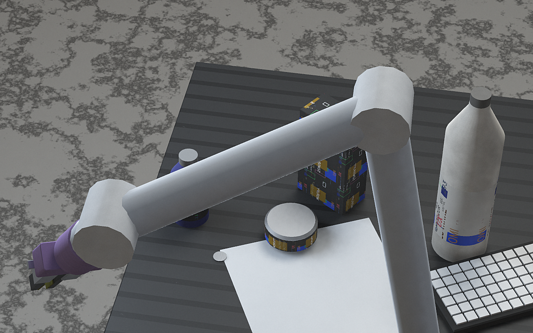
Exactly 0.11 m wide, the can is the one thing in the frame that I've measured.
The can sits 2.85 m from the camera.
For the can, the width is 0.11 m.
